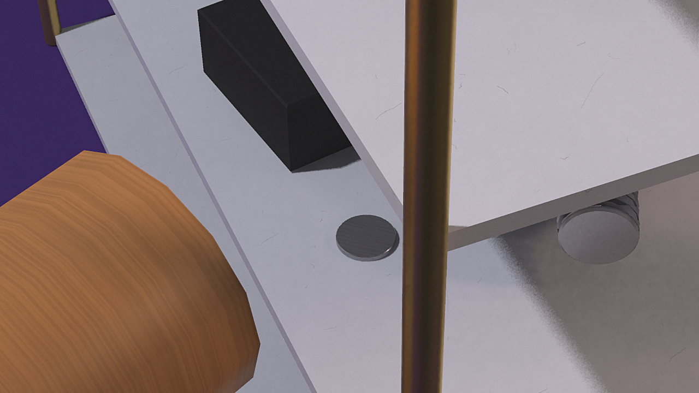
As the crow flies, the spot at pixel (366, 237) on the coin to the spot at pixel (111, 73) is 12.4 in.
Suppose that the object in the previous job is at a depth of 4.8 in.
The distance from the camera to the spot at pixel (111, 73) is 31.4 in.
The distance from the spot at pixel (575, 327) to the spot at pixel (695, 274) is 1.8 in.
